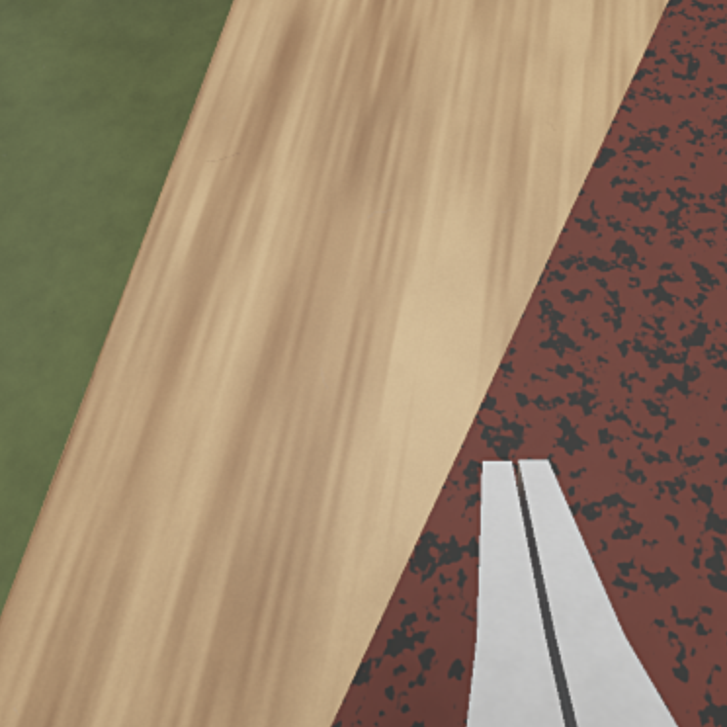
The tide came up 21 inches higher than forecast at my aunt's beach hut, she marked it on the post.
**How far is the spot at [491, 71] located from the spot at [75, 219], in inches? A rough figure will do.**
43

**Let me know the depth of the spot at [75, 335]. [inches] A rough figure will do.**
42

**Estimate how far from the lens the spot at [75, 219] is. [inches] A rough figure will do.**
46

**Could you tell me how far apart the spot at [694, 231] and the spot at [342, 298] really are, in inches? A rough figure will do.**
4

